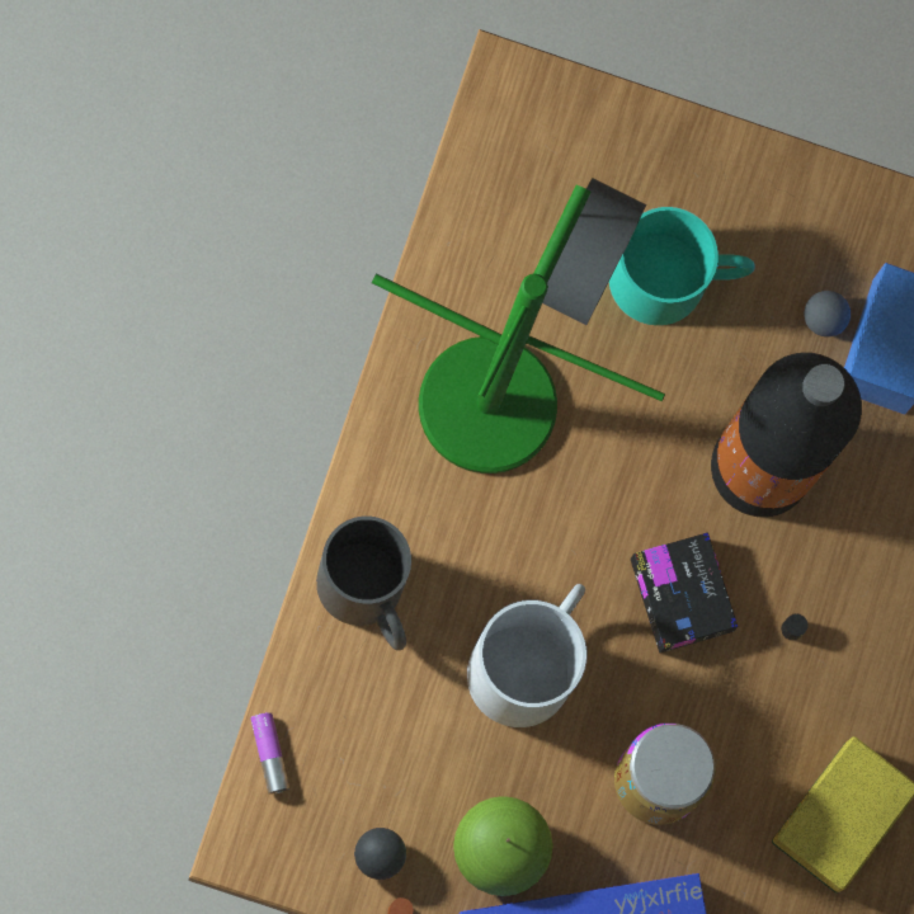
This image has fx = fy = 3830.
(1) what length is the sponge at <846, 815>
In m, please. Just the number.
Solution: 0.11
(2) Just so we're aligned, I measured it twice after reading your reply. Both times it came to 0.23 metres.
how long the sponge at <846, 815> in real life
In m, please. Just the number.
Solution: 0.23
